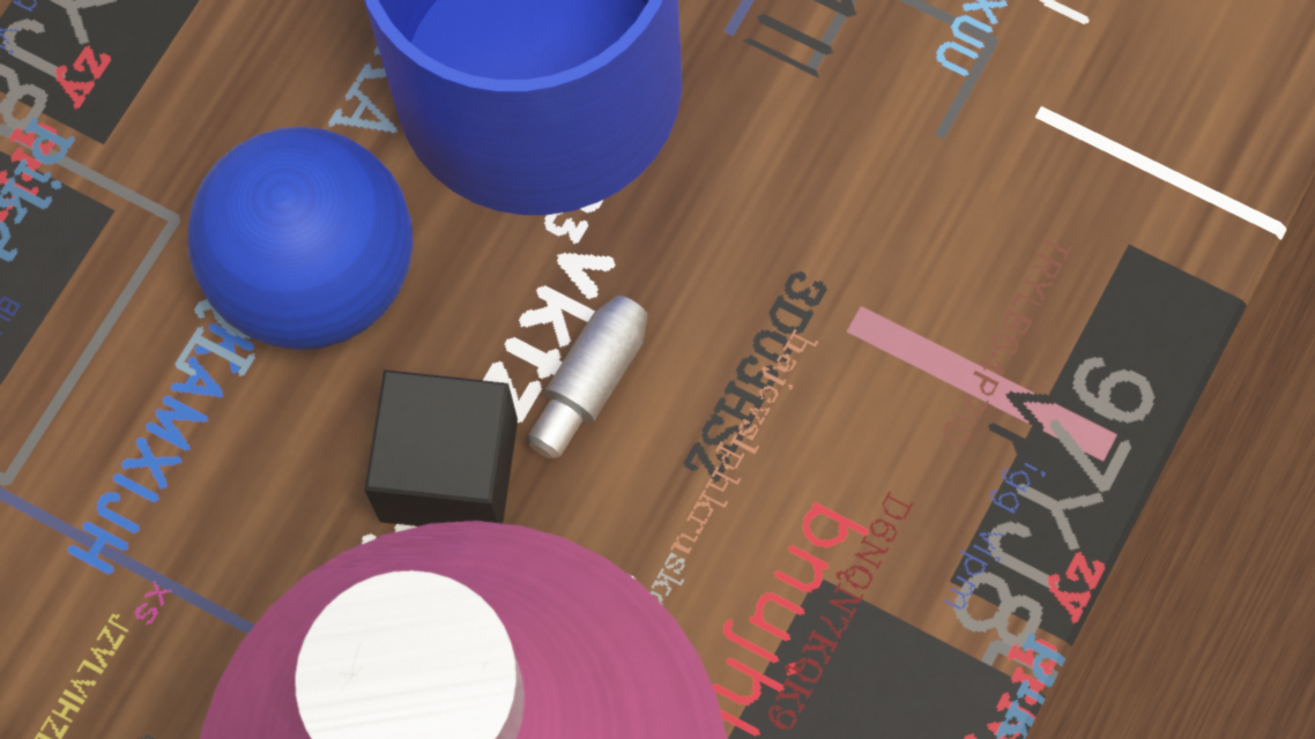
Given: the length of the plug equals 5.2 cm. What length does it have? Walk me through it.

True span ≈ 5.2 cm (your figure)
Answer: 5.2 cm
